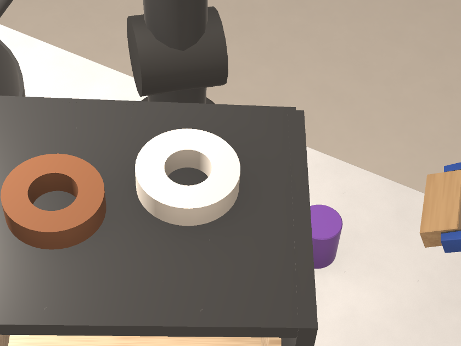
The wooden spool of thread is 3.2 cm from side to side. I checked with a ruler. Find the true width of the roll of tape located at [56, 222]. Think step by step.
Distance: about 61.9 cm
Edge pixels: (3, 211), (104, 192)
Size in pixels = sqrt((104 - 3)^2 + (211 - 192)^2) = 103 px
Focal length: about 960 px
Physical size = distance * size in pixels / focal length = 61.9 * 103 / 960 = 6.6 cm
